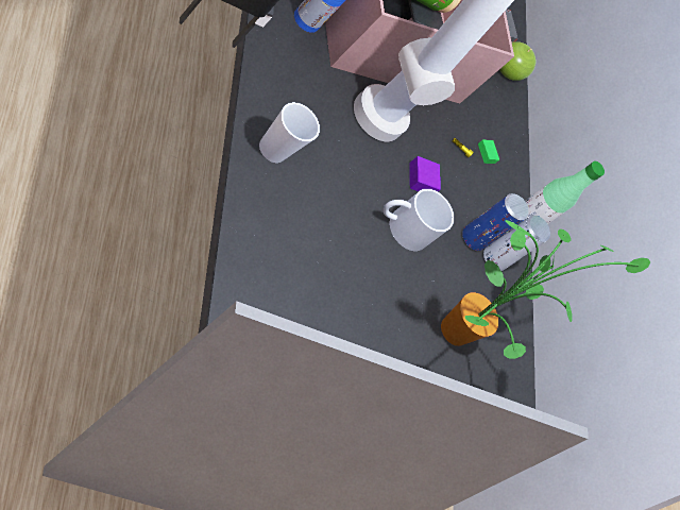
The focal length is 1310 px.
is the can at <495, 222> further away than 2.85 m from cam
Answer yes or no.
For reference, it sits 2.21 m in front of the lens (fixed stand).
no

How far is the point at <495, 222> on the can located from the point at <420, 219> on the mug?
0.15 m

